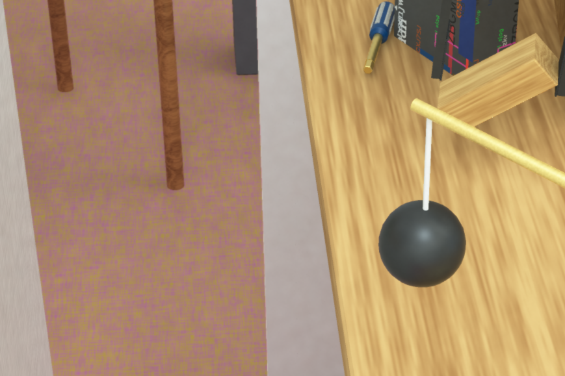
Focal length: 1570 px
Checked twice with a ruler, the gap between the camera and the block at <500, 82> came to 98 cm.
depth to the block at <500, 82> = 98 cm.
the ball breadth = 4 cm.
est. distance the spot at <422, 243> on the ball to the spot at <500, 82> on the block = 29 cm.
